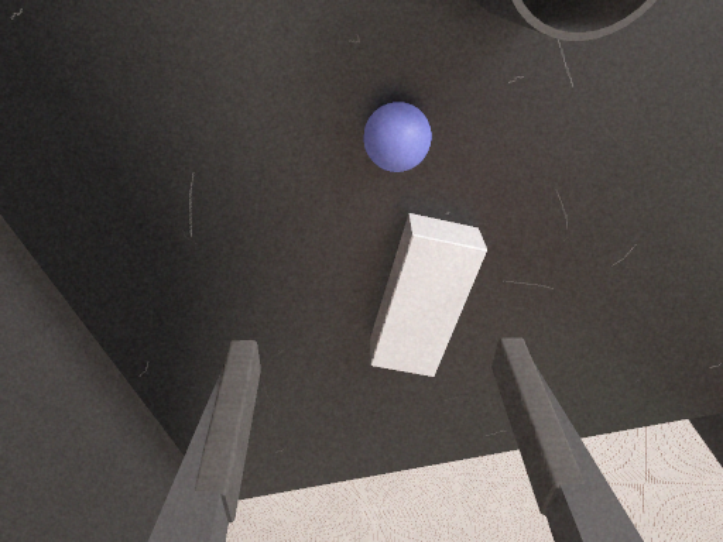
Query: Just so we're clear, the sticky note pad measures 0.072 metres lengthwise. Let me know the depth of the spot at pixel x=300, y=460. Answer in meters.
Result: 0.478
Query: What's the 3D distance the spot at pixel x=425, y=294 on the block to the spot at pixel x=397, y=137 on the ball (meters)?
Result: 0.112
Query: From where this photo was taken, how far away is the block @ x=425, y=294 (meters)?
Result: 0.332
